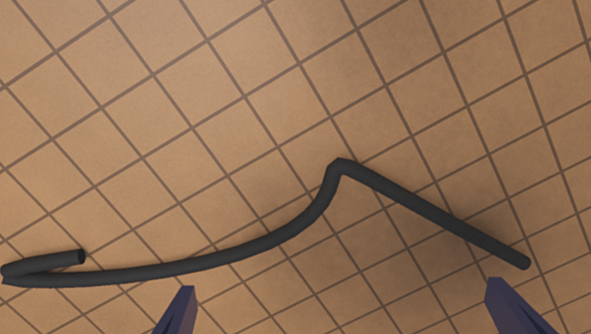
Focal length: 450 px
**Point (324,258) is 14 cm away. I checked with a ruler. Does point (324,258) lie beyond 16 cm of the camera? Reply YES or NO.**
NO

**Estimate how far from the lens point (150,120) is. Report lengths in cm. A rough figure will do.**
12

